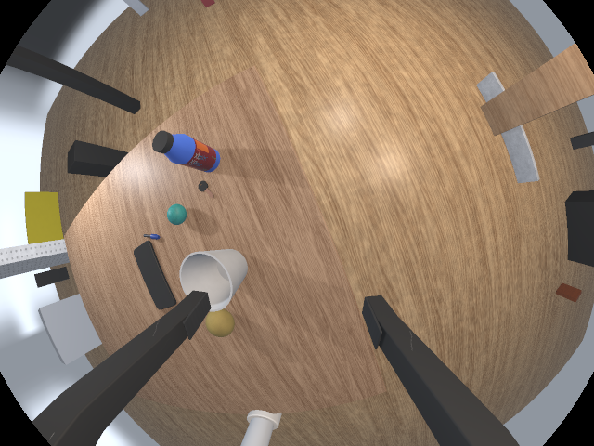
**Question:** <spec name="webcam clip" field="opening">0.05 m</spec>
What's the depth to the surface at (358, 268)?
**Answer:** 1.04 m

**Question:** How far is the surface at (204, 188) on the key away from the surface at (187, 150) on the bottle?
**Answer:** 0.11 m

